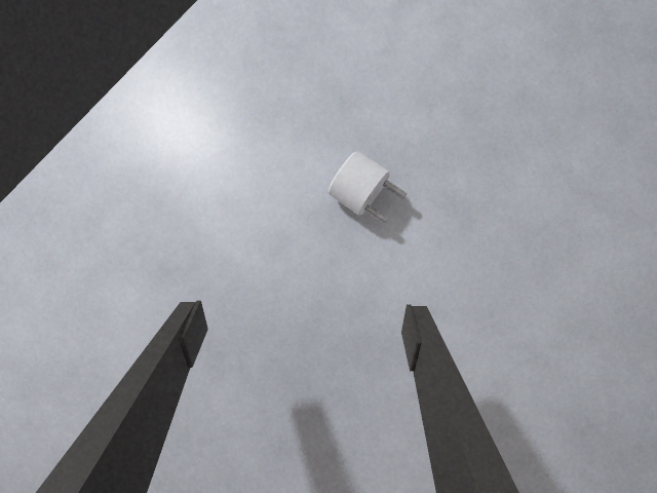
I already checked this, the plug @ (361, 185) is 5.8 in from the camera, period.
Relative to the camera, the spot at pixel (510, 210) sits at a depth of 6.4 in.
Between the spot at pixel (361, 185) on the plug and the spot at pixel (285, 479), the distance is 5.2 in.
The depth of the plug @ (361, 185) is 5.8 in.
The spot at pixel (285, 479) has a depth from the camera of 5.8 in.
